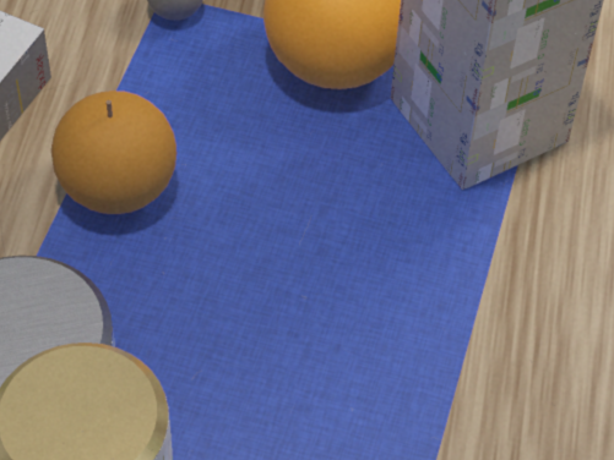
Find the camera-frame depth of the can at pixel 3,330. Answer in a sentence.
The can at pixel 3,330 sits about 72 cm away.
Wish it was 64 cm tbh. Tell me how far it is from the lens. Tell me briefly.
Close to 72 cm.
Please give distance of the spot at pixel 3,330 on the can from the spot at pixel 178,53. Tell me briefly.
Estimated: 21 cm.
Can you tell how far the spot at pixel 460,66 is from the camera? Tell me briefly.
76 cm.
